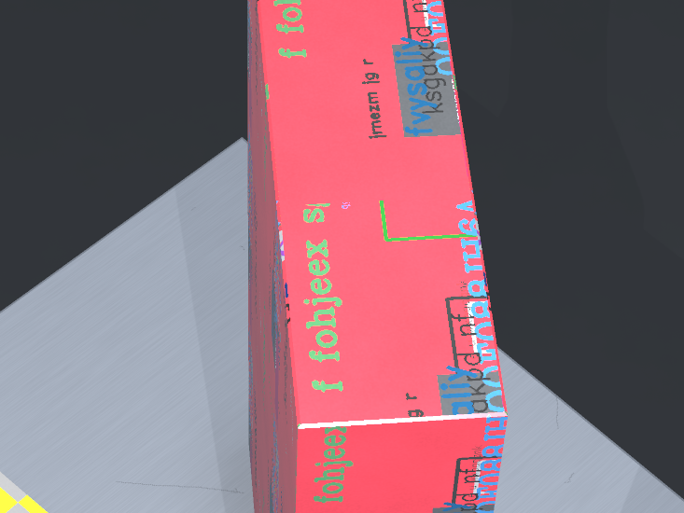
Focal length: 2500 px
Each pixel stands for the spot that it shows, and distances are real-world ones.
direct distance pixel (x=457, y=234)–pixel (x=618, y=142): 1541 mm.
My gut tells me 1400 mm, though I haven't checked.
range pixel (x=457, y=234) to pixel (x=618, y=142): 1541 mm.
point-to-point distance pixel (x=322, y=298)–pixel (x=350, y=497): 54 mm.
